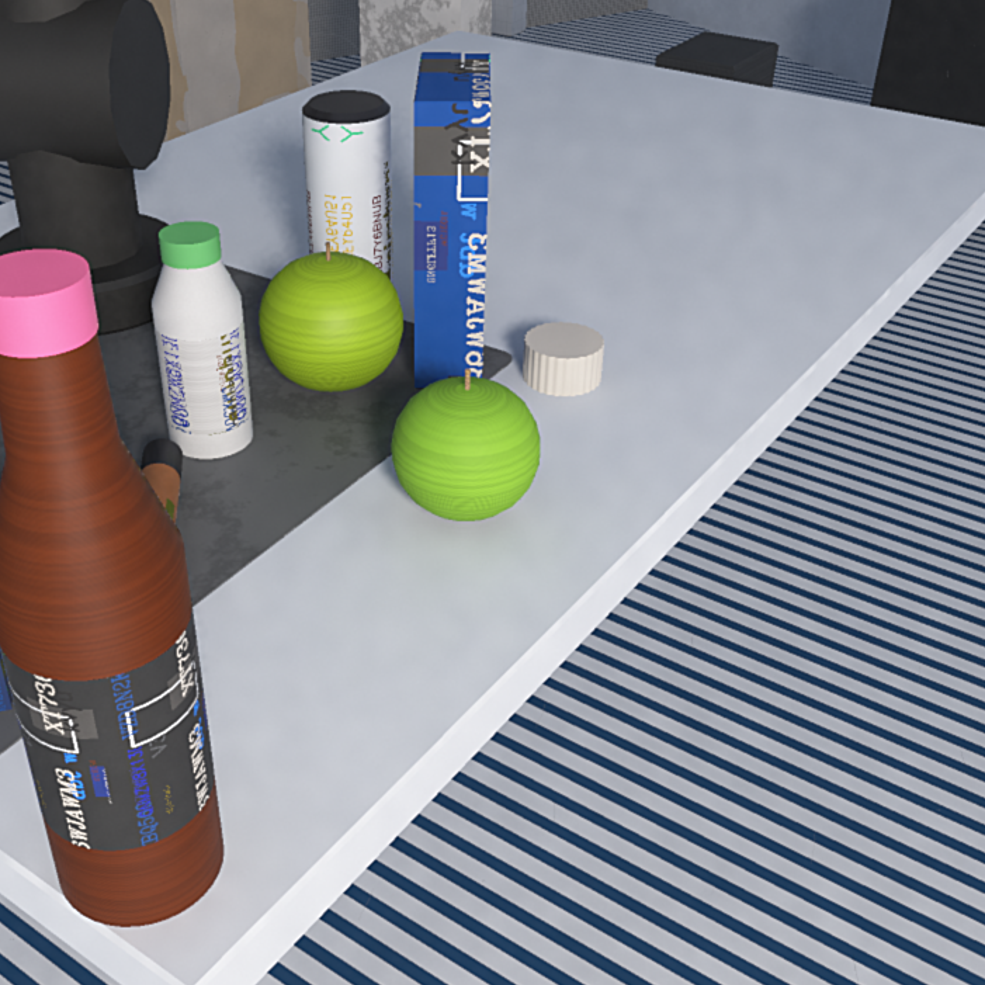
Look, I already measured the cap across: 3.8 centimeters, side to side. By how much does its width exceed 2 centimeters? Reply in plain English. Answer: That comes to 1.8 centimeters.
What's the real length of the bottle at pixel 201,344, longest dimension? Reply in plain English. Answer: It's 10.5 centimeters long.
